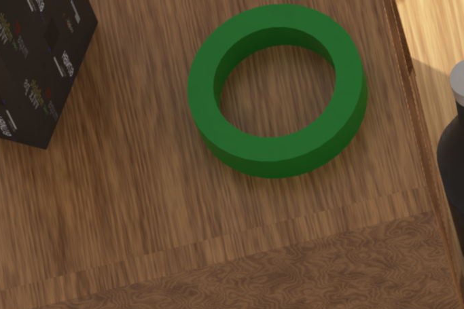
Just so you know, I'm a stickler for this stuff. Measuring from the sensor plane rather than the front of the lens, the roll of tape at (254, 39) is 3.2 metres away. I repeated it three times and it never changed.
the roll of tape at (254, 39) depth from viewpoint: 3.2 metres
